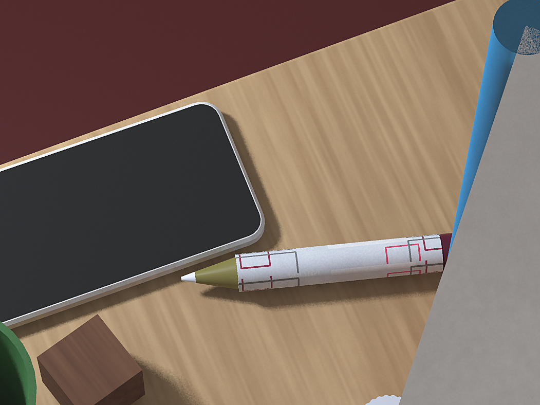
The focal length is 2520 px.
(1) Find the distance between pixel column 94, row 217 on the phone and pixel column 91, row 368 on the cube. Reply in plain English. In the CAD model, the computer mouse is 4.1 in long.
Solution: They're about 3.4 in apart.
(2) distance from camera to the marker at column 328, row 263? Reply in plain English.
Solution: Around 45.1 in.
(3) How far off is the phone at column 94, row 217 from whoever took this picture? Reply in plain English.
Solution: That's 45.7 in.
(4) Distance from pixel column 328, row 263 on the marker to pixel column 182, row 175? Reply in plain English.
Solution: About 3.2 in, straight-line.
